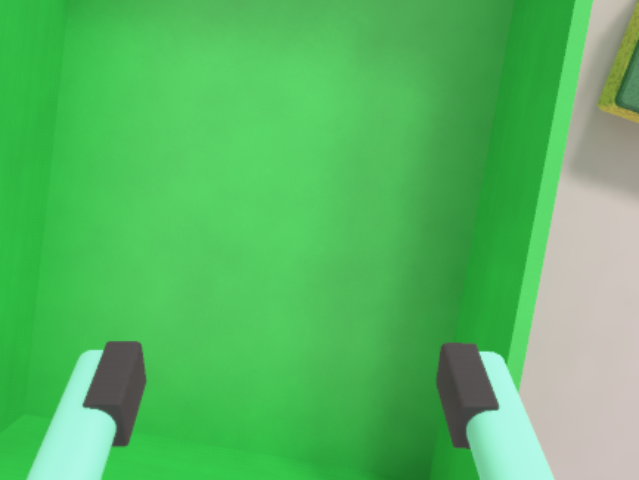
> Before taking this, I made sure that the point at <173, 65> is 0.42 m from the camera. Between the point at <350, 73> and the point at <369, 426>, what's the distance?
0.23 m
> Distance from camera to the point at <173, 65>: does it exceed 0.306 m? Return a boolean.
true
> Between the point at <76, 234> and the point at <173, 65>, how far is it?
0.128 m
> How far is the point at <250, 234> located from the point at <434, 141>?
0.132 m
